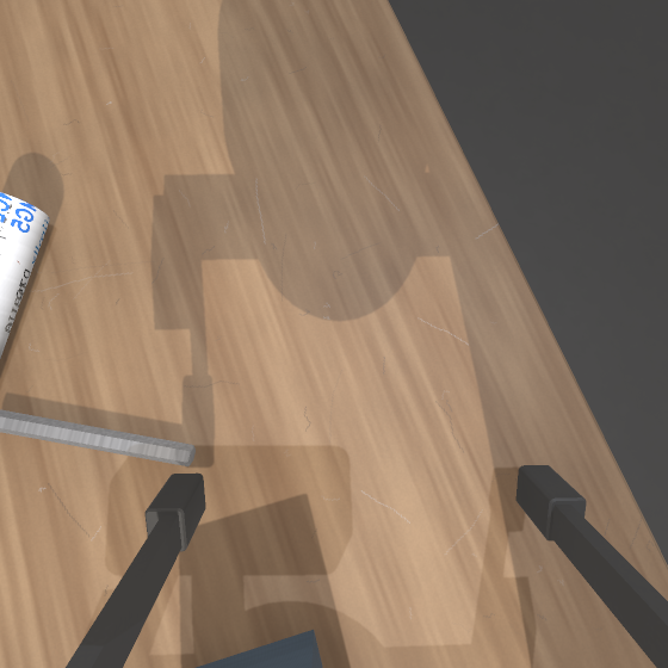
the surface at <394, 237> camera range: 5.6 inches
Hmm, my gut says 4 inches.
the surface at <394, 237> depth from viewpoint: 5.6 inches
